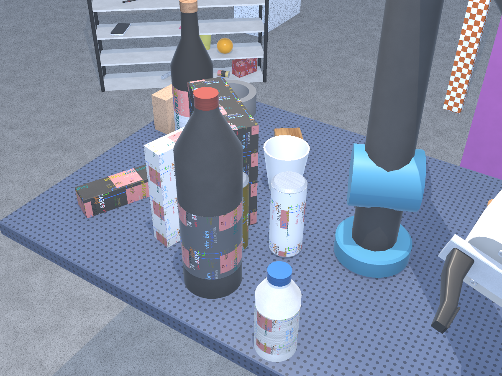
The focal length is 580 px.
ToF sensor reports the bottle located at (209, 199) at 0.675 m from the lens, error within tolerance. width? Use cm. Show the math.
Distance = 67.5 cm (given)
Opposite edges: (176, 192), (242, 192)
Apparent size = 242 - 176 = 66 px
Physical size = distance * apparent size / focal length = 67.5 * 66 / 580 = 7.7 cm
